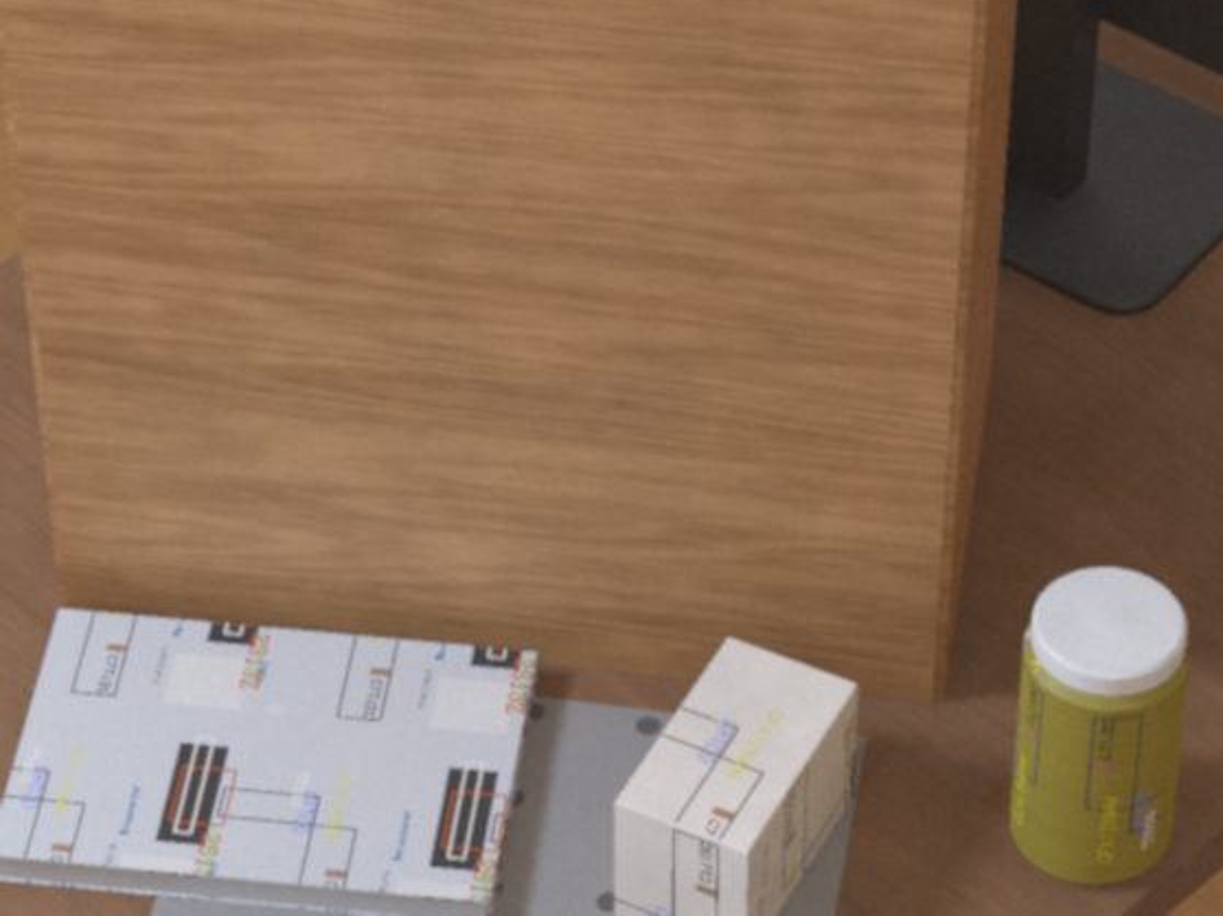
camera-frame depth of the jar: 2.29m.
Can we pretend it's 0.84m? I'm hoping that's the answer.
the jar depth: 2.29m.
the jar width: 0.08m.
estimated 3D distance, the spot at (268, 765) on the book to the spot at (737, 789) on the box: 0.24m.
